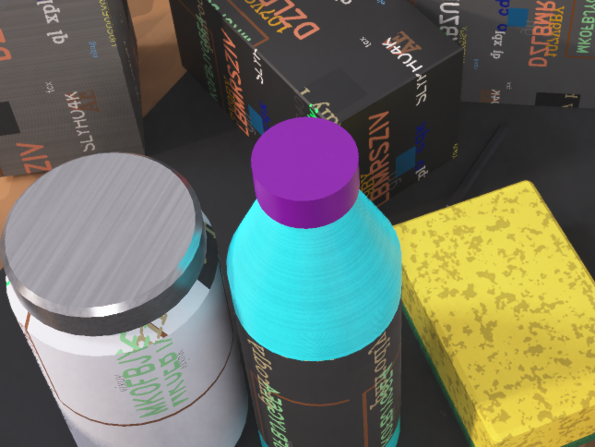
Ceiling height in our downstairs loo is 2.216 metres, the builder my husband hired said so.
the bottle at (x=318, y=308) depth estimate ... 0.351 metres
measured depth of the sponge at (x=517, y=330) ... 0.441 metres
